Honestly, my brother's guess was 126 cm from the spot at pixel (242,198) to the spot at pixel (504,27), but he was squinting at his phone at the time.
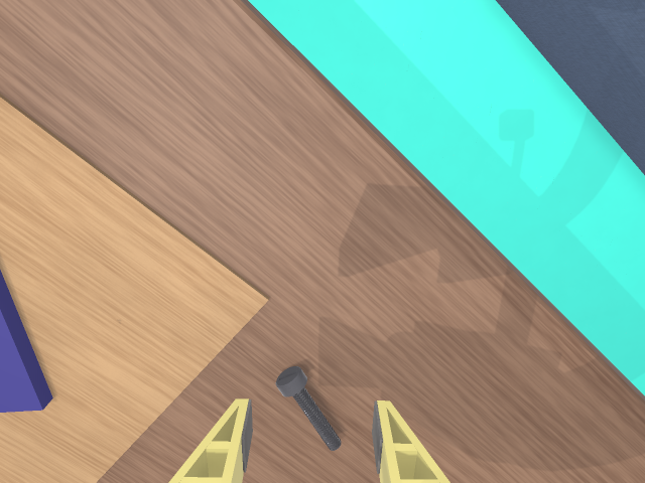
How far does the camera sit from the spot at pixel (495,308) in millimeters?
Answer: I'd estimate 235 millimetres.
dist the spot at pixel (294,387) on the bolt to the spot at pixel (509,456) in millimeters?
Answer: 130 millimetres
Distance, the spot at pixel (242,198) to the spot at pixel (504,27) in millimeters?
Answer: Somewhere around 1002 millimetres.
